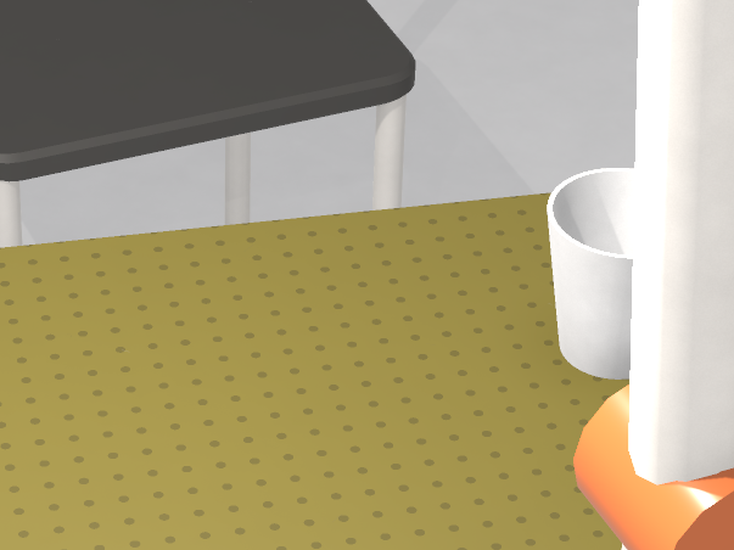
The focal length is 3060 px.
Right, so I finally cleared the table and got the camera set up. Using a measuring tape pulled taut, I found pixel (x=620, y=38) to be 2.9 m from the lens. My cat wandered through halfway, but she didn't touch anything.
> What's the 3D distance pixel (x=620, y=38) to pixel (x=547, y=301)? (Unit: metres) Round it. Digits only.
1.58
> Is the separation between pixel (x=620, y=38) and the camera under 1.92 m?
no
